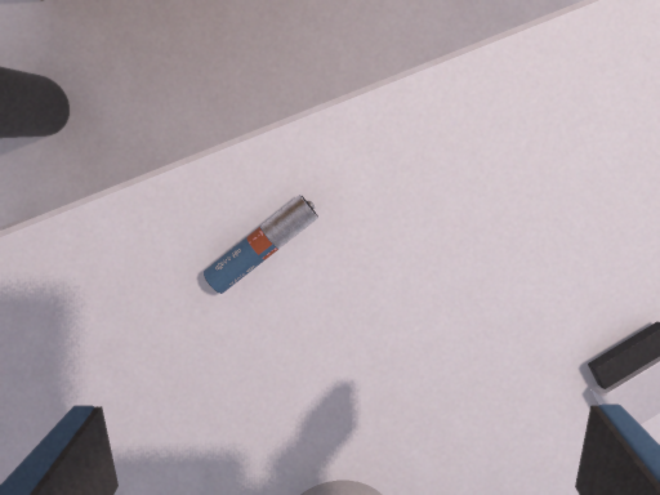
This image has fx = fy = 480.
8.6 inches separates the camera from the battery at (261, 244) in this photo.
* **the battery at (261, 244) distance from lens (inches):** 8.6
